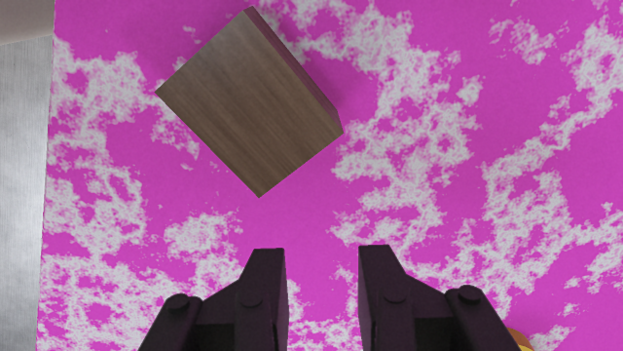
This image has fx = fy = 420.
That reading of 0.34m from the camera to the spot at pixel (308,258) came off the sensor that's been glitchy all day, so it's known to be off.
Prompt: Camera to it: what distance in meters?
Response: 0.256

